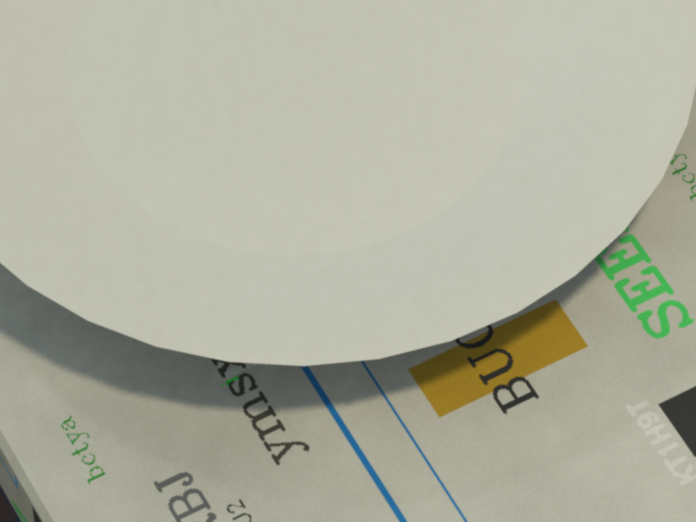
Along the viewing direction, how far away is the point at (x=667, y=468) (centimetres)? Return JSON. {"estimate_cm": 89.6}
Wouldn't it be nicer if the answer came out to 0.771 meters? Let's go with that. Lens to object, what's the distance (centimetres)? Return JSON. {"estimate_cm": 89.6}
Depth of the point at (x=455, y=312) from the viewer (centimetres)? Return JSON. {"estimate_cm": 89.5}
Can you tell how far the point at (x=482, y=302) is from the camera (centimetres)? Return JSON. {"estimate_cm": 89.6}
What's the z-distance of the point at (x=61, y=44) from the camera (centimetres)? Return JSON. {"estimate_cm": 96}
